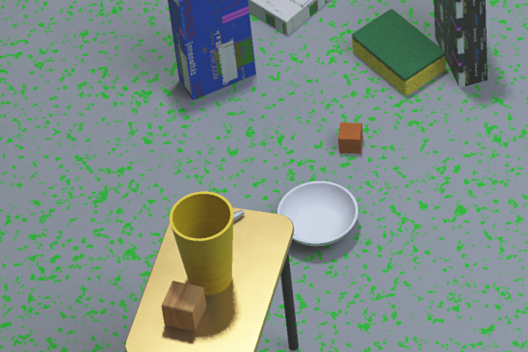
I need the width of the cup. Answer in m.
0.06 meters

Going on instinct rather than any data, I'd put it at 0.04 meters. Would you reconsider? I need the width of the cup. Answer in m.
0.06 meters

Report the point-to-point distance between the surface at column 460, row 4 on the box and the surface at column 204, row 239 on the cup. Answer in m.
0.58 meters

